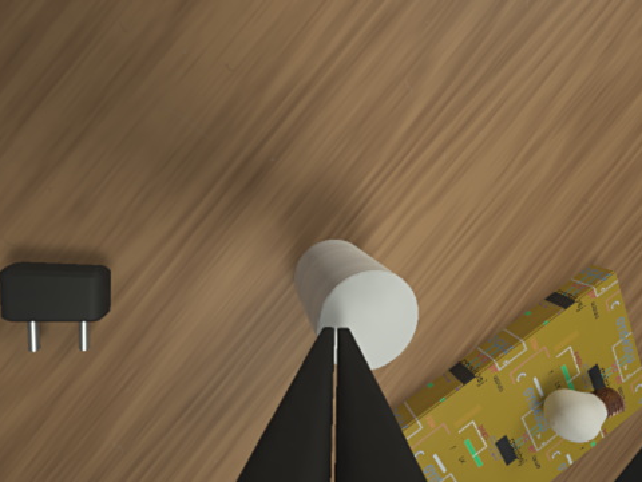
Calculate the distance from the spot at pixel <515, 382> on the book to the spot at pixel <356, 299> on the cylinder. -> ~16.1 centimeters.
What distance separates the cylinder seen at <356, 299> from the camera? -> ~13 centimeters.
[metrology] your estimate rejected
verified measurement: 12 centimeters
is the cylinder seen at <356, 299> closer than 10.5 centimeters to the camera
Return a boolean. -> False
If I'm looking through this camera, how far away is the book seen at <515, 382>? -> ~20 centimeters.
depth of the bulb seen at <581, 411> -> ~18.6 centimeters.
